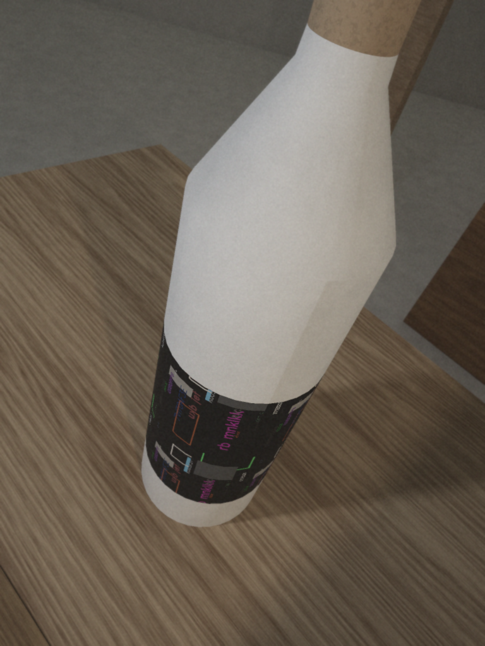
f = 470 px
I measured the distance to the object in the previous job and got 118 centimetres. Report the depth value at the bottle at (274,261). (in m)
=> 0.161
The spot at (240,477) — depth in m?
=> 0.277
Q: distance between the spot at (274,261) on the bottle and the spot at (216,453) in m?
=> 0.131
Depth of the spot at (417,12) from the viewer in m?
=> 1.364
